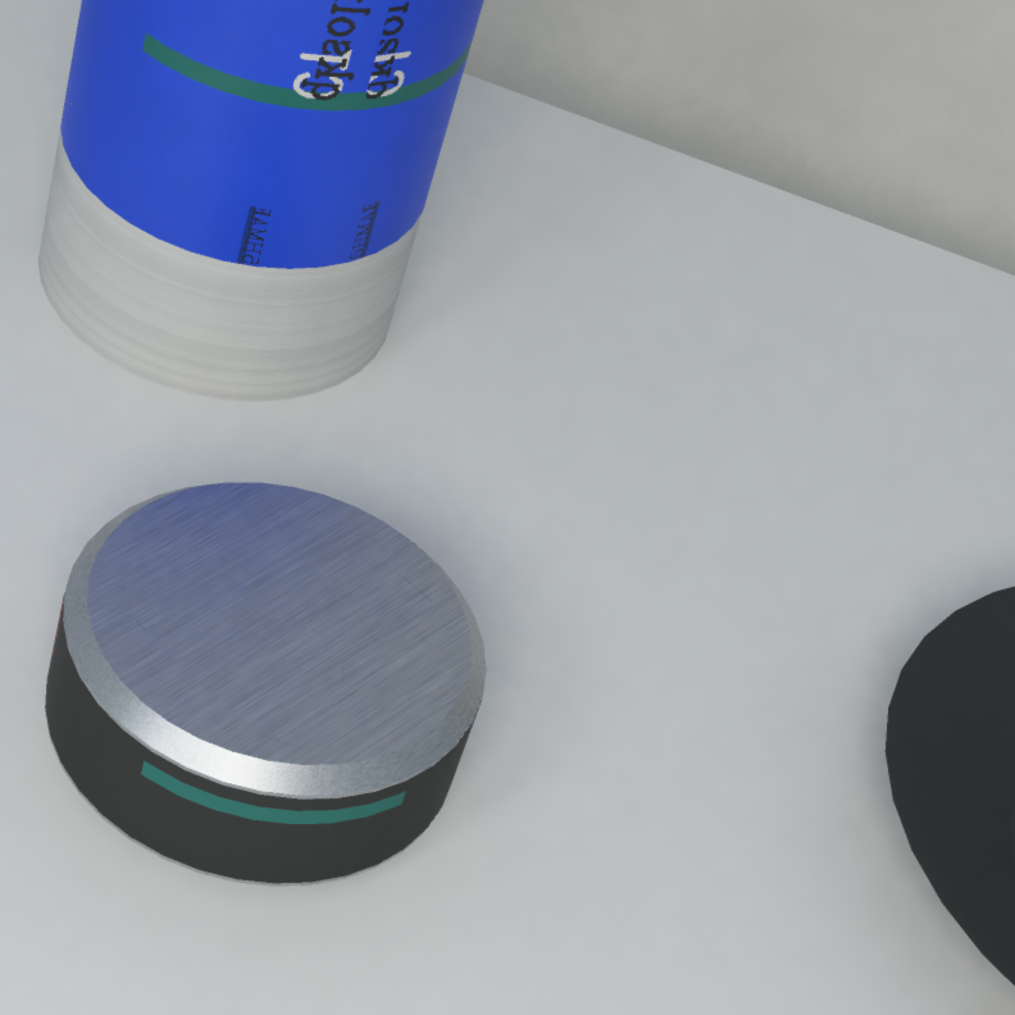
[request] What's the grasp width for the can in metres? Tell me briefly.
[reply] Around 0.082 metres across.
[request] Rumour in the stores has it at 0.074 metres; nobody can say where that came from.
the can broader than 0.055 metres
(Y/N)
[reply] Y.
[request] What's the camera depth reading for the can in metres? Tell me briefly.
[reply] Approximately 0.512 metres.
